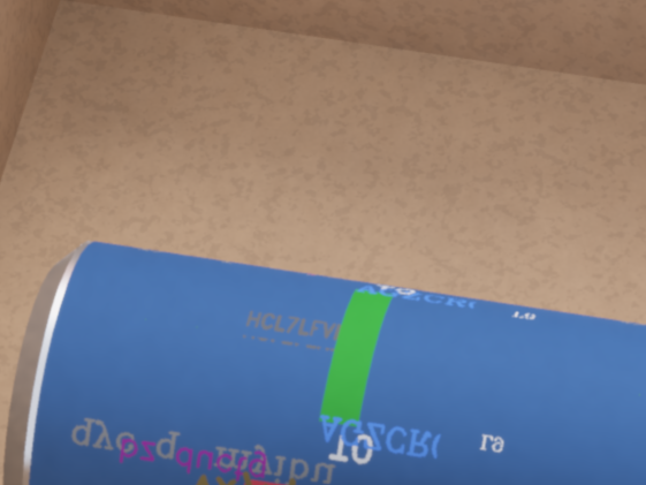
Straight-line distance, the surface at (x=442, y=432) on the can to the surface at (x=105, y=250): 64 mm.
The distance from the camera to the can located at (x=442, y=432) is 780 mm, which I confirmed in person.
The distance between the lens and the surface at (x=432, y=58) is 896 mm.
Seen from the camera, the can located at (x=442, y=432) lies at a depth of 780 mm.
